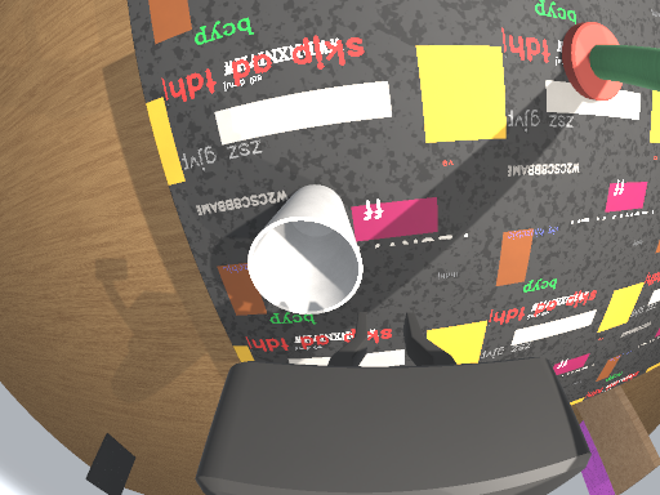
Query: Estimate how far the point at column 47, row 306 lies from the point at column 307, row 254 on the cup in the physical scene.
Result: 191.9cm
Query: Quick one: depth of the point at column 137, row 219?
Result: 100.6cm
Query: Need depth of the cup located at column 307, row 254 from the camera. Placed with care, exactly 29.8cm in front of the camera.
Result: 29.8cm
